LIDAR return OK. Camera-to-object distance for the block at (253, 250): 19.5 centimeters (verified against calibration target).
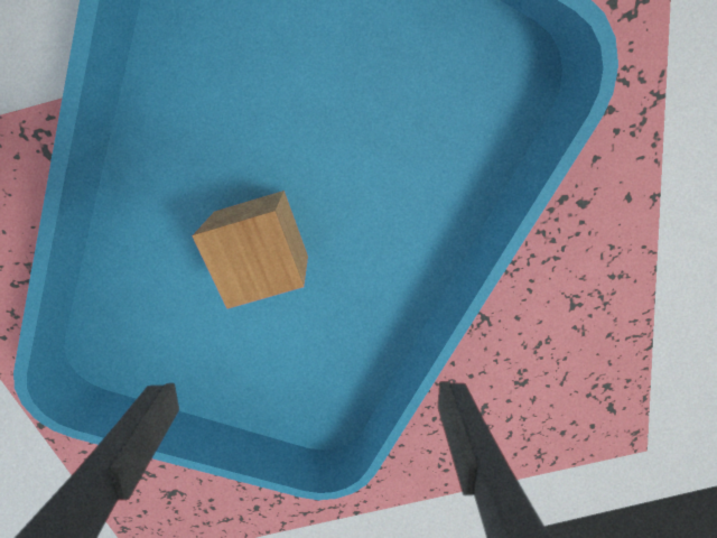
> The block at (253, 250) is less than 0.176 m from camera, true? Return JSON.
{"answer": false}
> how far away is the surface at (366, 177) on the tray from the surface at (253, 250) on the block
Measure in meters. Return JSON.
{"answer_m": 0.072}
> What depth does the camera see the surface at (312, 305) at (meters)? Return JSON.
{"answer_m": 0.253}
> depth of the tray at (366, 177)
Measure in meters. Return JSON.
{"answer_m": 0.224}
